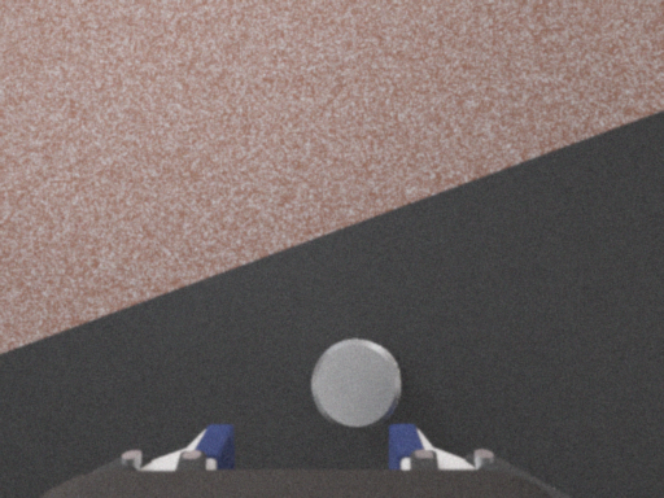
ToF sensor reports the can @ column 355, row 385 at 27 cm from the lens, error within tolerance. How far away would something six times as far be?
That would be 162 cm.
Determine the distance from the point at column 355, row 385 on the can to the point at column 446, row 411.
10.9 cm
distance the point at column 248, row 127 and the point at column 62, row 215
I get 45.9 cm.
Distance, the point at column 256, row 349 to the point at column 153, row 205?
I get 80.6 cm.
